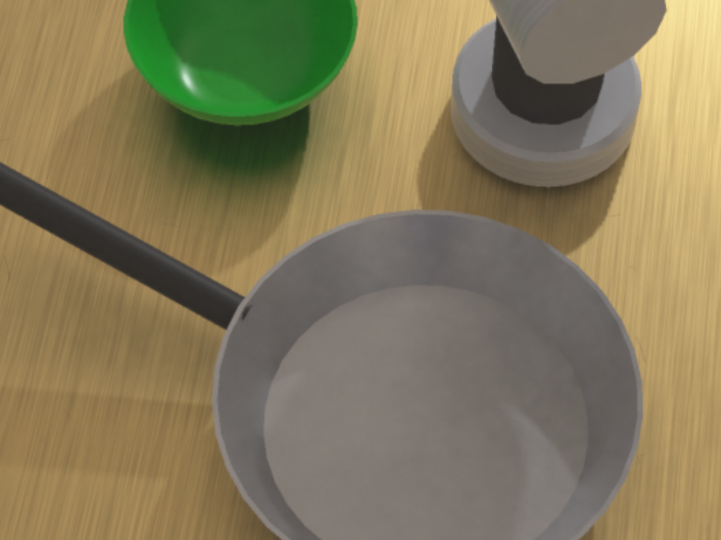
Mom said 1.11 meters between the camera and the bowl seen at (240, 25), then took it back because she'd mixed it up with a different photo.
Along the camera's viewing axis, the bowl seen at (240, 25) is 1.37 meters out.
